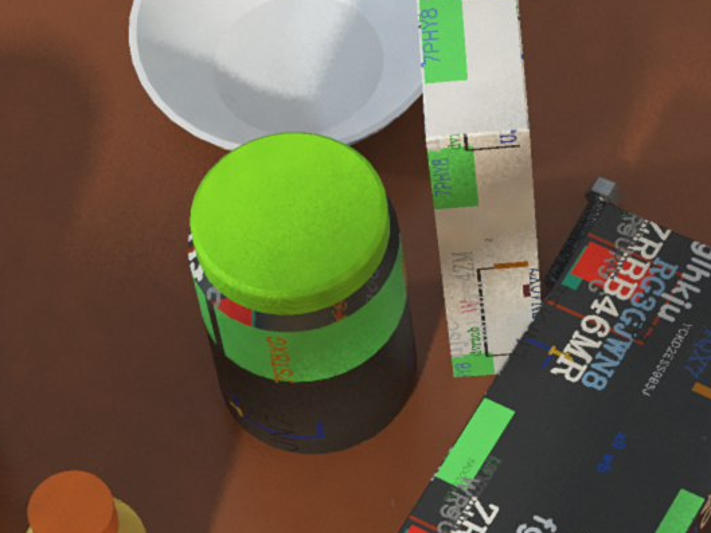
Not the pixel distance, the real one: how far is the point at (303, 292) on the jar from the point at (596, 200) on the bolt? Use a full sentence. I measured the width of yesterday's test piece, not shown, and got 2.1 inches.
Between the point at (303, 292) on the jar and the point at (596, 200) on the bolt, the distance is 7.1 inches.
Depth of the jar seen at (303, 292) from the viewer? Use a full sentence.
The camera sees the jar seen at (303, 292) at a depth of 43.7 inches.
